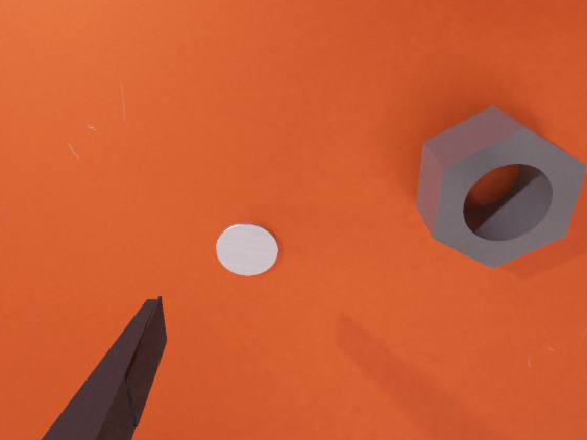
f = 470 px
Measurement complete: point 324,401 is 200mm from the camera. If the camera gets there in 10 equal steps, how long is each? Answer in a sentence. That comes to 20mm.
